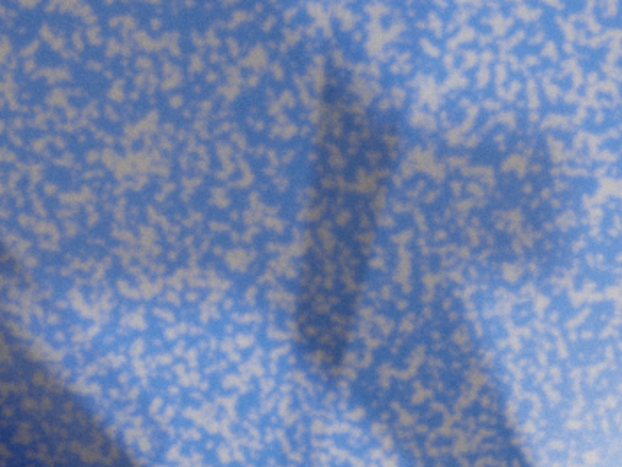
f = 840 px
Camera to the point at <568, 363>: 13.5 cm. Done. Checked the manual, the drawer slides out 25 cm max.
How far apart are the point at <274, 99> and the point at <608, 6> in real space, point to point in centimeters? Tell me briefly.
I get 5.2 cm.
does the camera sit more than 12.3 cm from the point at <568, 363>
Yes.
